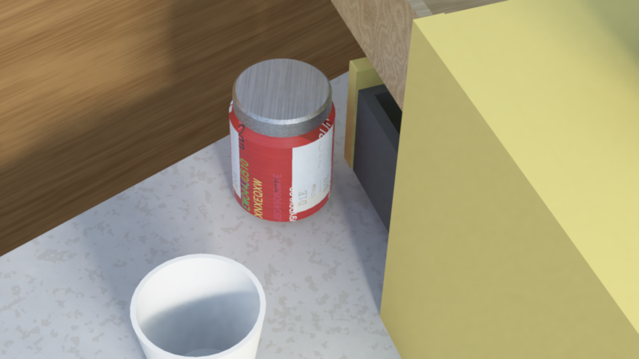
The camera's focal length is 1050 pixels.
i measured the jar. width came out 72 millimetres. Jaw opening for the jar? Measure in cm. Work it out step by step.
True span ≈ 7.2 cm (from the question)
Answer: 7.2 cm
